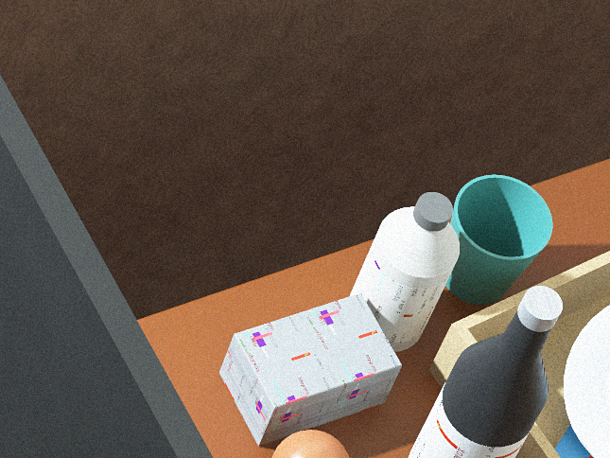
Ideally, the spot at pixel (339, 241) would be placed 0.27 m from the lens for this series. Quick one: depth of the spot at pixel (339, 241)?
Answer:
3.14 m.
